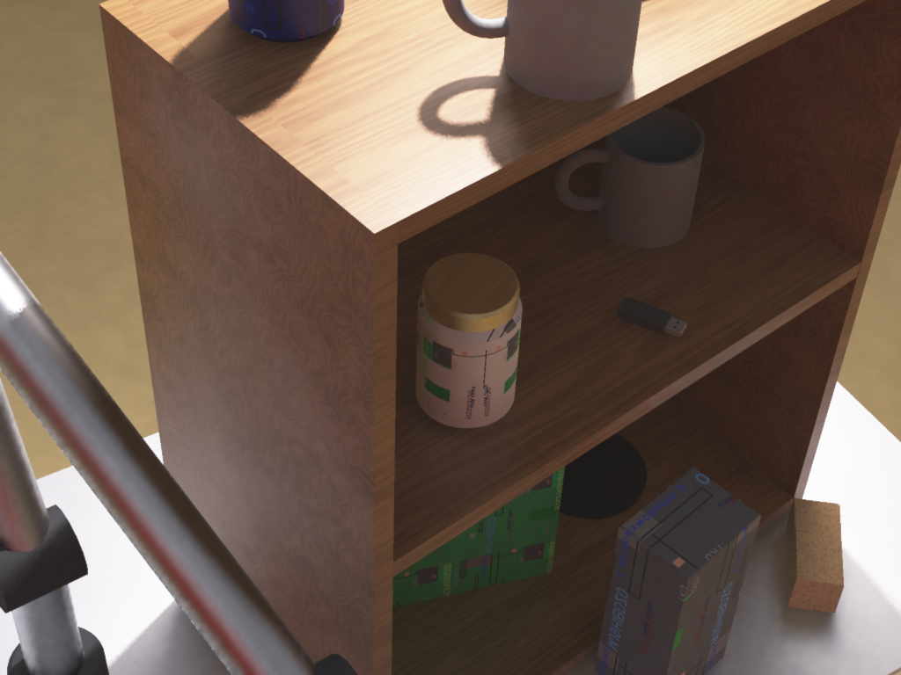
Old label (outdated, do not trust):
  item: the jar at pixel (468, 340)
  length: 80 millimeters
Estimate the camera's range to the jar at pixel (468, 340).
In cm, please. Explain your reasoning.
True size ≈ 11.3 cm
Edges: (463, 427), (473, 253)
Size in the image = √((473 - 463)² + (427 - 253)²) = 174 px
Focal length ≈ 1600 px
Distance = focal length · true size / size in the image = 1600 · 11.3 / 174 = 103.9 cm
